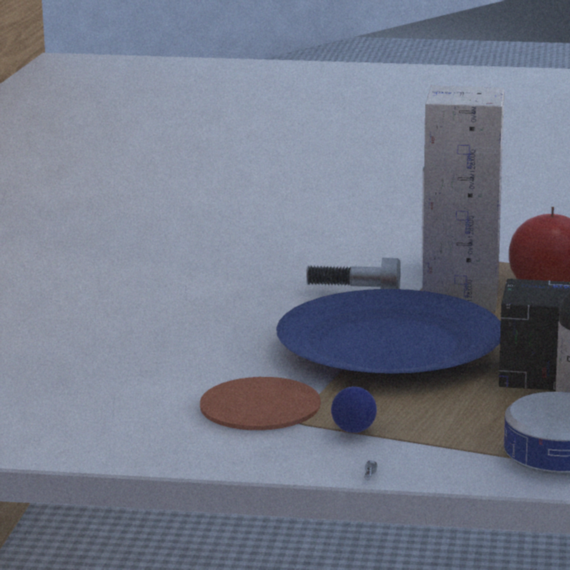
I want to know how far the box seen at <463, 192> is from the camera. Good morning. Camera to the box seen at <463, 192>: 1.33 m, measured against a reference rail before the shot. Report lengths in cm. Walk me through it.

Distance ≈ 133.0 cm (your figure)
There's nothing to calculate: the depth is 133.0 cm.
